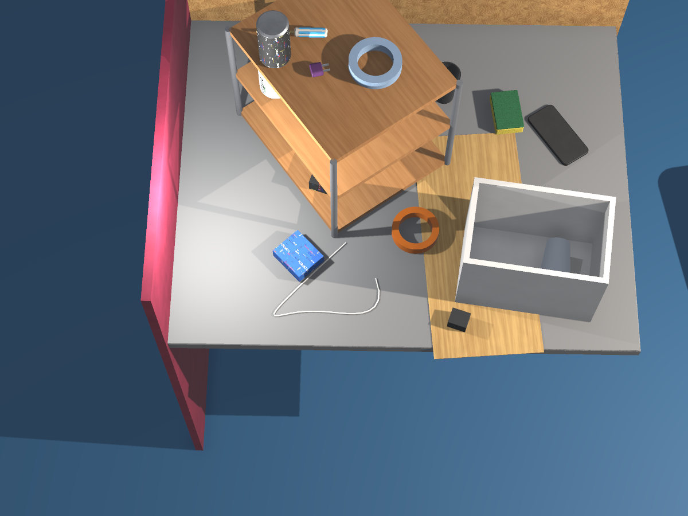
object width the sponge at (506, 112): 0.07 meters
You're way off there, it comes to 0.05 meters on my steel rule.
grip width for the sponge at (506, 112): 0.05 meters
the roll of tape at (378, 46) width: 0.08 meters
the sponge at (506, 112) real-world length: 0.08 meters
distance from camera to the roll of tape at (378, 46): 2.08 meters
